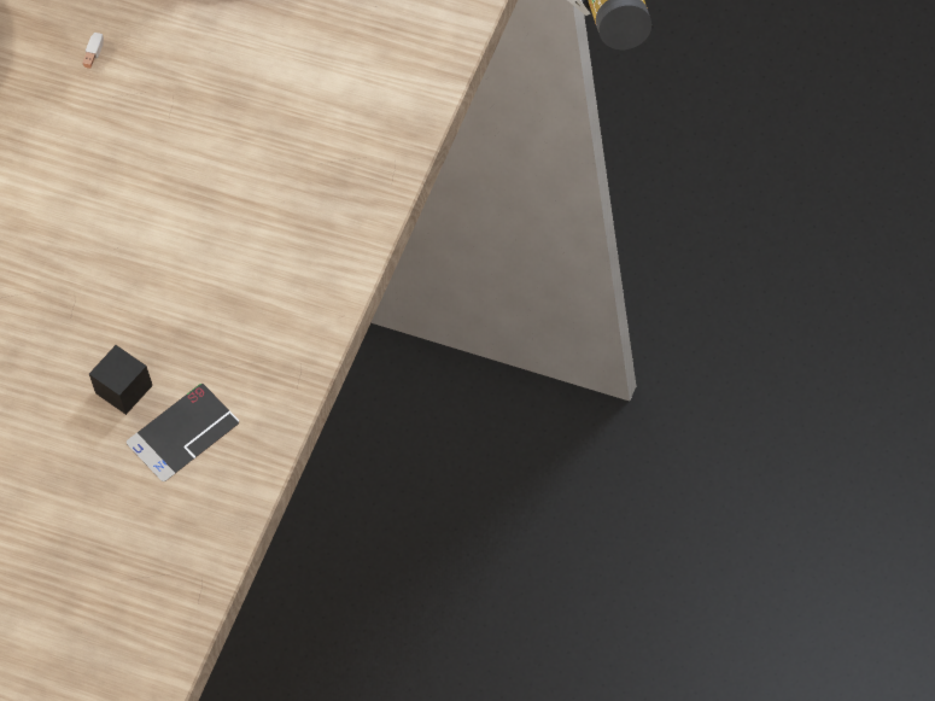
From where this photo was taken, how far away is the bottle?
Around 12.6 feet
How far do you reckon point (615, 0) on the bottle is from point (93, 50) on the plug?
Around 2.1 feet
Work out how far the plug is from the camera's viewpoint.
Around 14.1 feet
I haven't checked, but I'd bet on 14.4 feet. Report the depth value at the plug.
Around 14.1 feet
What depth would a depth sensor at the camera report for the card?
Around 13.4 feet
